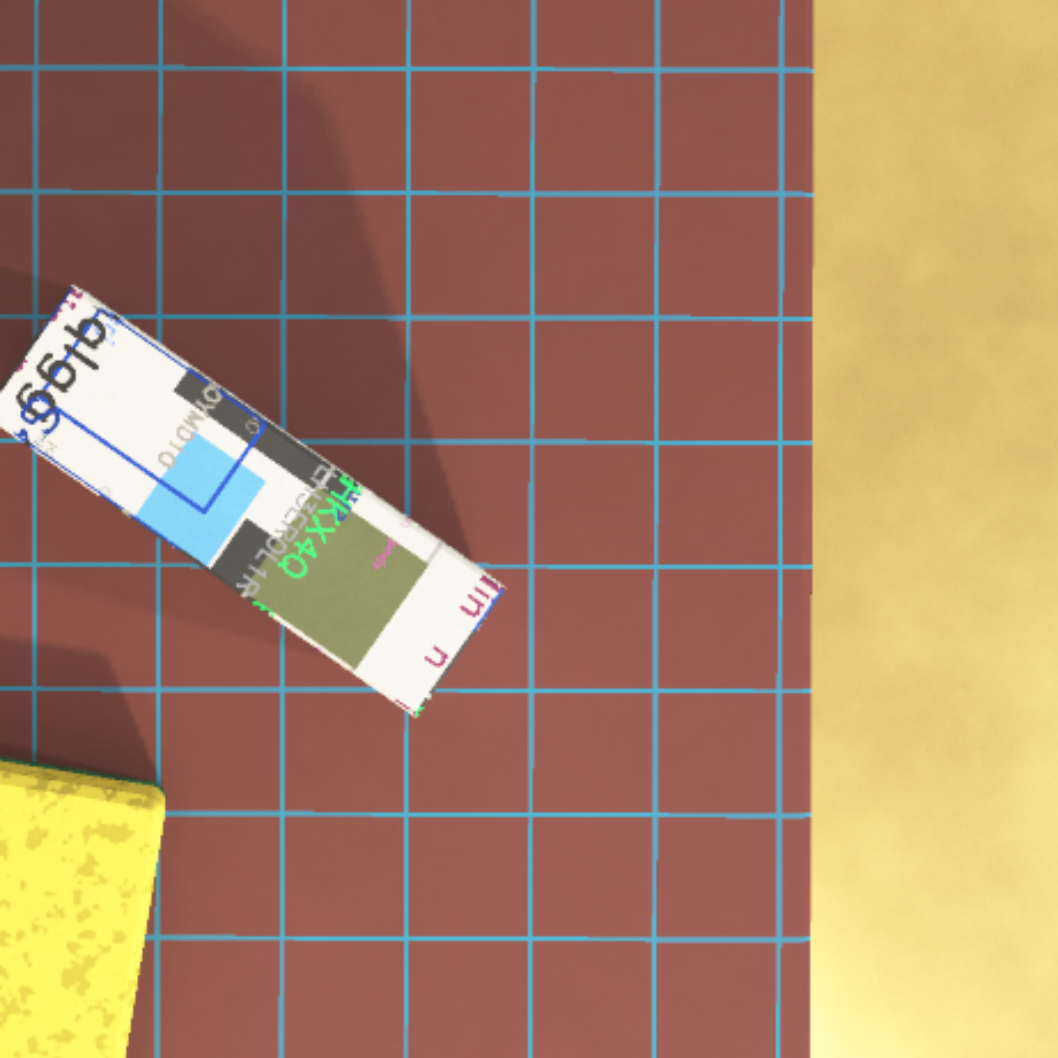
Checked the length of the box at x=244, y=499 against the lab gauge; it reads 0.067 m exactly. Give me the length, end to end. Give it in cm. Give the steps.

Physical size = 6.7 cm (given)
Answer: 6.7 cm
